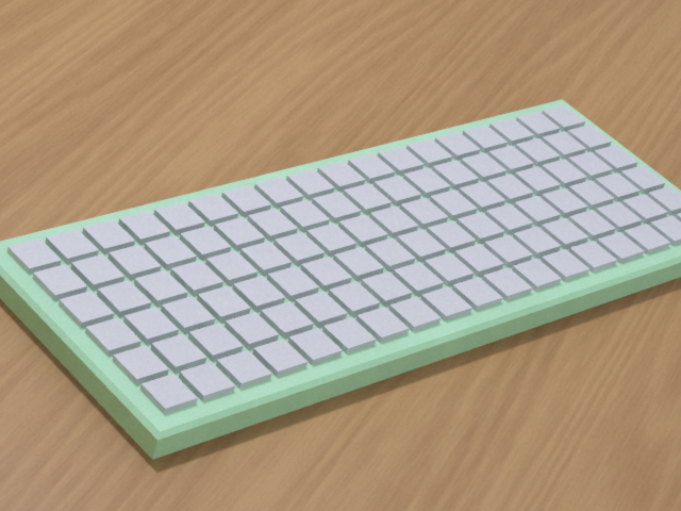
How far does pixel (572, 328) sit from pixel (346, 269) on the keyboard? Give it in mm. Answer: 111
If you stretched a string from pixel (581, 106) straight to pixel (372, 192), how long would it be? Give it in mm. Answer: 195
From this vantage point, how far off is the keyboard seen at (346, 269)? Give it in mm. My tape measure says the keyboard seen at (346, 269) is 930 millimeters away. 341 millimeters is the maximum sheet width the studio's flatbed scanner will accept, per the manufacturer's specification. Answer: 930
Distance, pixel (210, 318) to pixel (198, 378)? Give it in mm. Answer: 40
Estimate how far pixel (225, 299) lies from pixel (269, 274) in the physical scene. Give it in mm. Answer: 30
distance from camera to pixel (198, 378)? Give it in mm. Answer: 842
